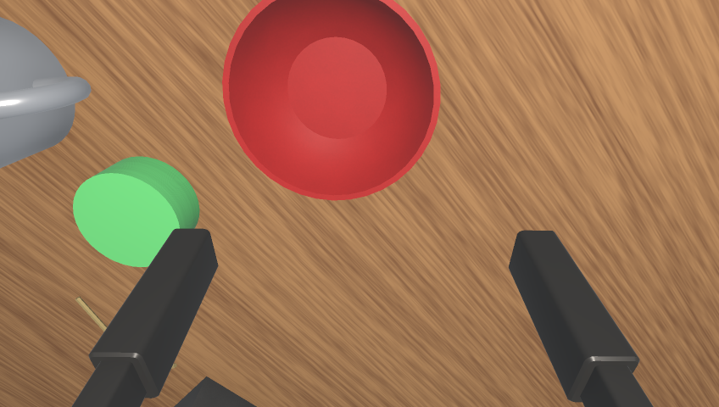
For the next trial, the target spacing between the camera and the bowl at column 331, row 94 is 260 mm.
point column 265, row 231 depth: 257 mm
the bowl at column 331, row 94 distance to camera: 212 mm
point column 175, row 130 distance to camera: 230 mm
